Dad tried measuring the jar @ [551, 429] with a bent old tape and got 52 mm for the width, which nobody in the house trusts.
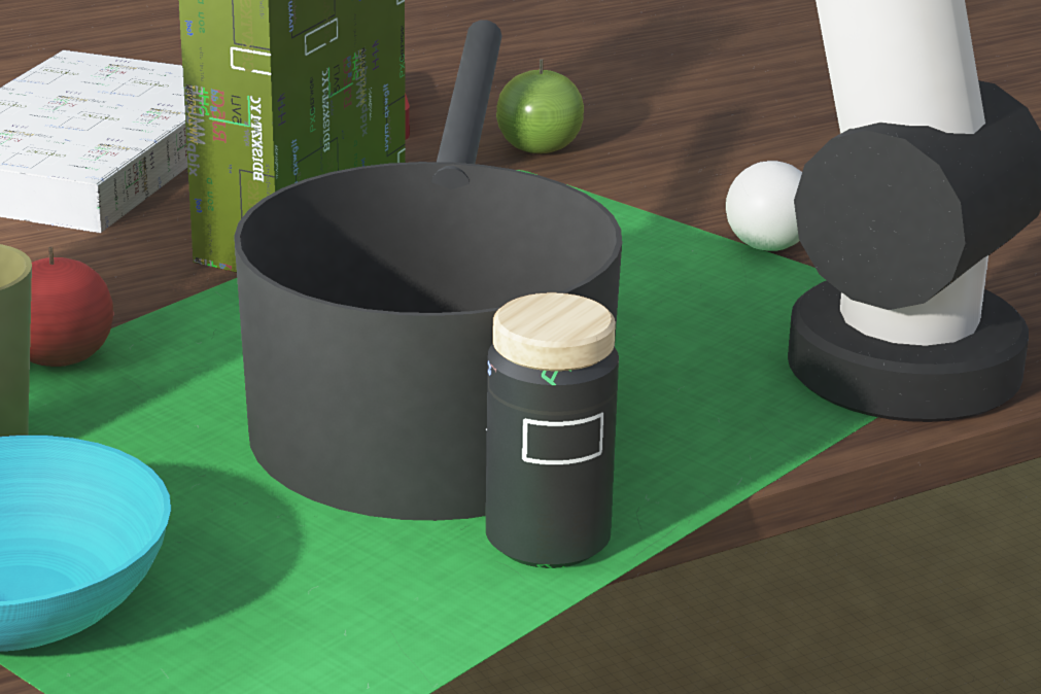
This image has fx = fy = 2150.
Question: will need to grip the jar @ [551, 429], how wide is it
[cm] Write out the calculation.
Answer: Distance from the camera ≈ 101.1 cm
Endpoints: (487, 429), (615, 431)
Size in pixels = sqrt((615 - 487)^2 + (431 - 429)^2) = 128 px
True size = distance from the camera * size in pixels / focal length = 101.1 * 128 / 2150 = 6.0 cm
